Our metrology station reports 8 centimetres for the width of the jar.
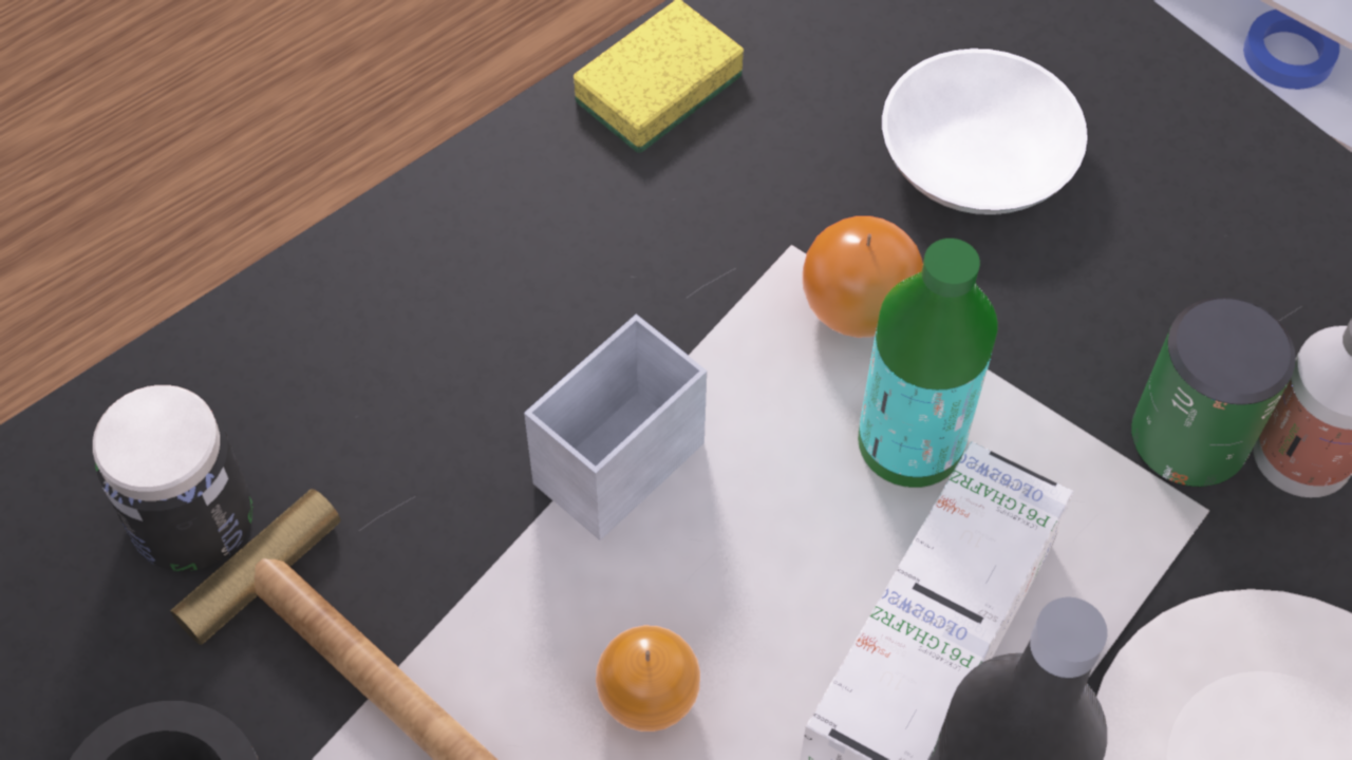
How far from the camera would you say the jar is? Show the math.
True size ≈ 8.0 cm (as stated)
Endpoints: (114, 507), (232, 448)
Size in the image = √((232 - 114)² + (507 - 448)²) = 132 px
Focal length ≈ 1890 px
Depth = focal length · true size / size in the image = 1890 · 8.0 / 132 = 114.5 cm
